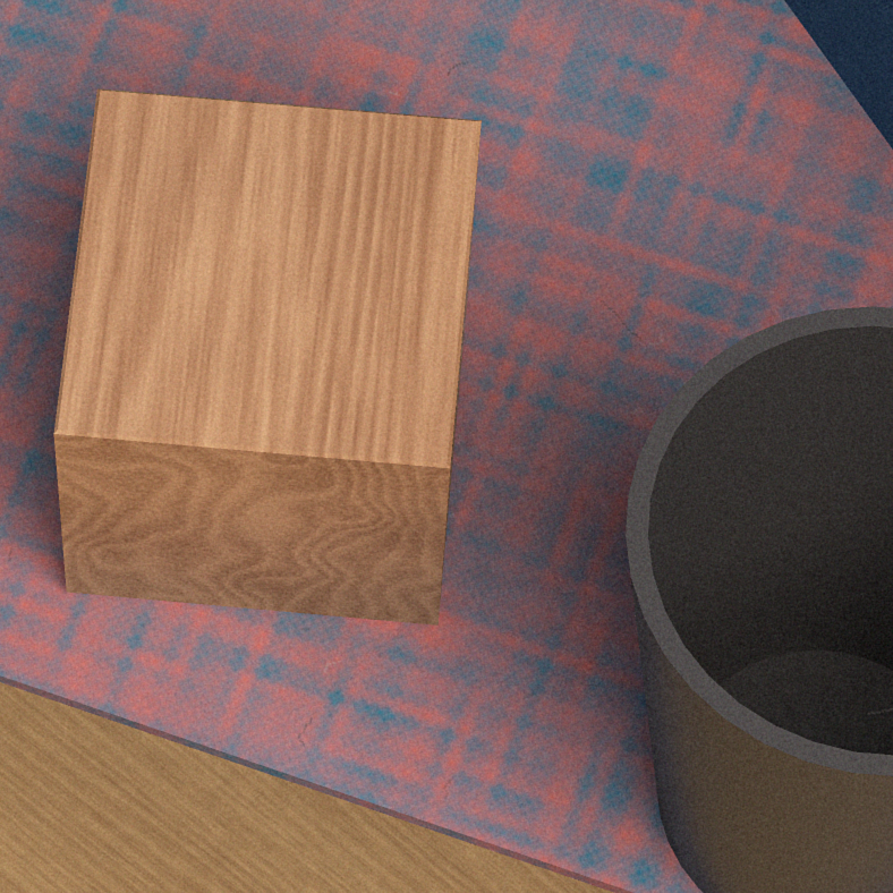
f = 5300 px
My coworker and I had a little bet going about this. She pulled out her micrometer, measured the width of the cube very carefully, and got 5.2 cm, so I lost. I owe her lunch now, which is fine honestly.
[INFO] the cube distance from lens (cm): 69.7
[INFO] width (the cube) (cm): 5.2
